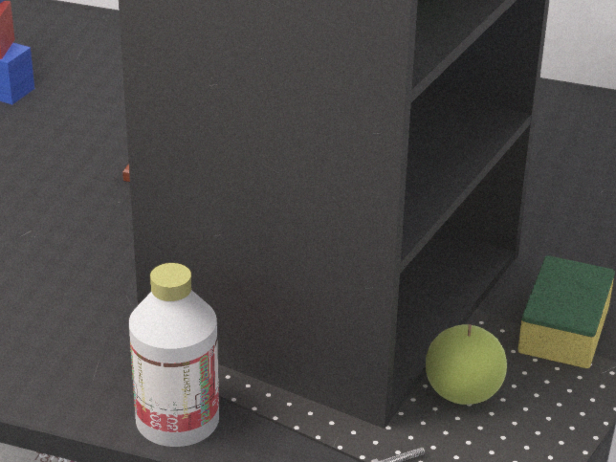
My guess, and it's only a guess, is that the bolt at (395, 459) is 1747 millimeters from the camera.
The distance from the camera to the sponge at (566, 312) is 1204 millimeters.
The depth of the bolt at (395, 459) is 1105 millimeters.
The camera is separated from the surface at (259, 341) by 1164 millimeters.
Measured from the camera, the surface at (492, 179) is 1298 millimeters away.
